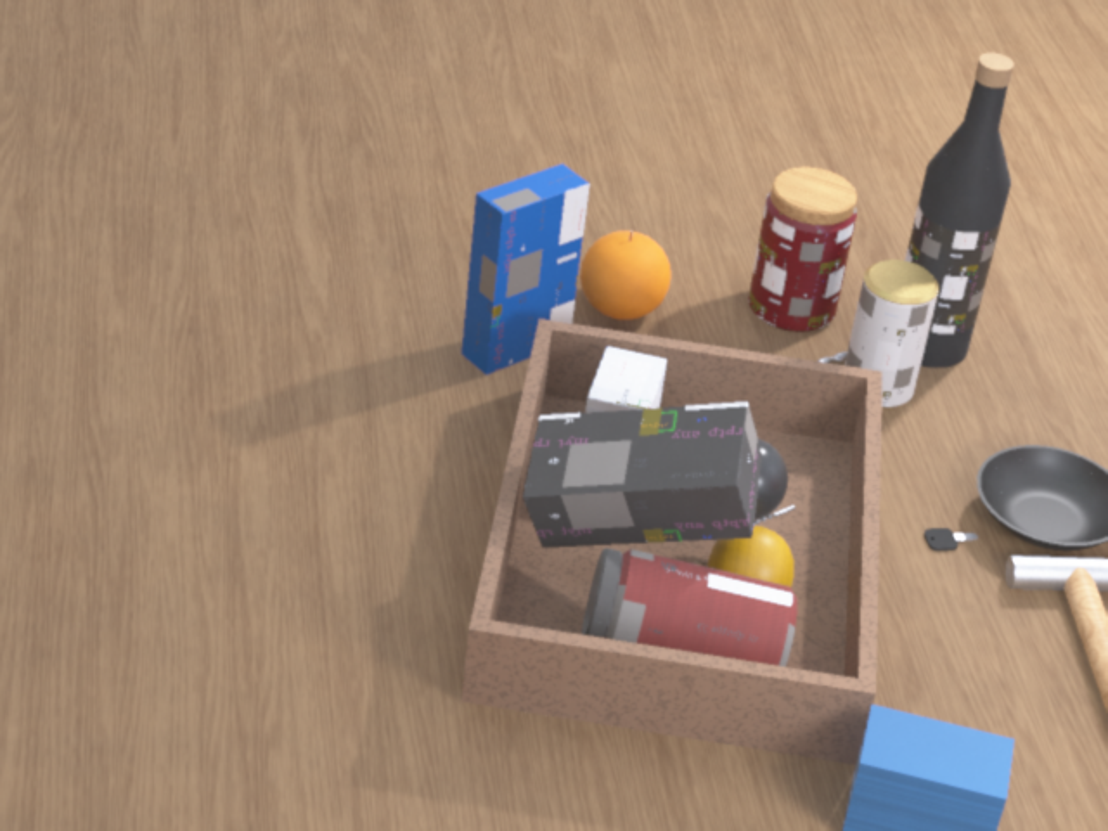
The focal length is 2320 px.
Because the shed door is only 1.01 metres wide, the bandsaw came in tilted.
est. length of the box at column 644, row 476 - 0.18 metres.
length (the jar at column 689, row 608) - 0.15 metres.
